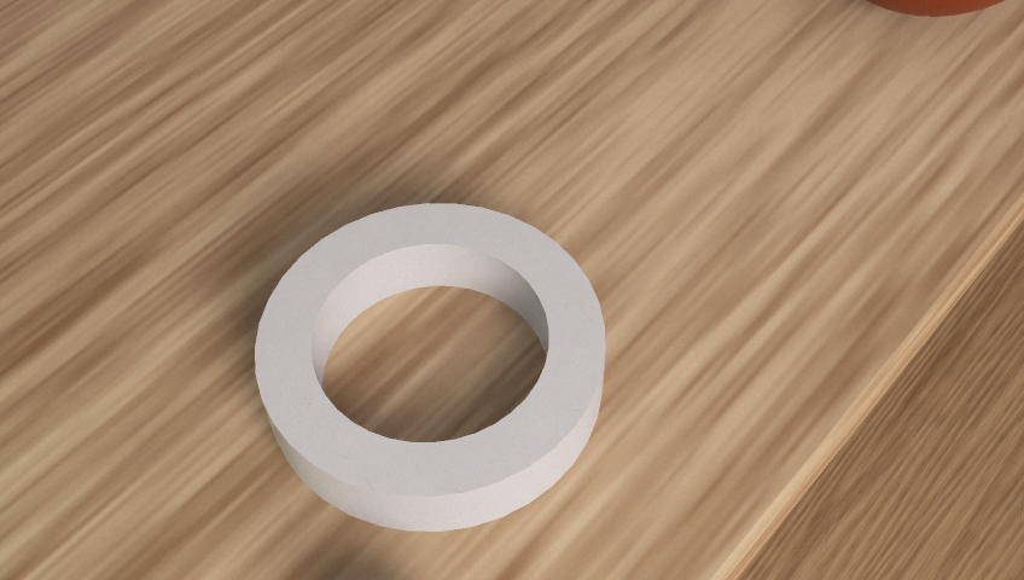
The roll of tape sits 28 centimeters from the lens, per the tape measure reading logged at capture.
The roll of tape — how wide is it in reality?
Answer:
8.5 centimeters
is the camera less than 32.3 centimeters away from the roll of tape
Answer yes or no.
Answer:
Yes
